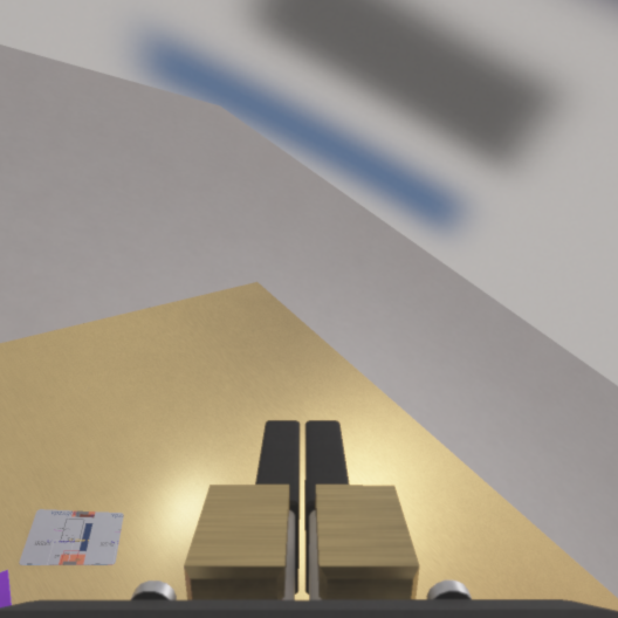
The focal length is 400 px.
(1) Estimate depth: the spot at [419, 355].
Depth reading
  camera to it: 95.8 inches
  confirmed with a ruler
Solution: 95.8 inches.
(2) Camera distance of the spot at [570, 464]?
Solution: 87.8 inches.
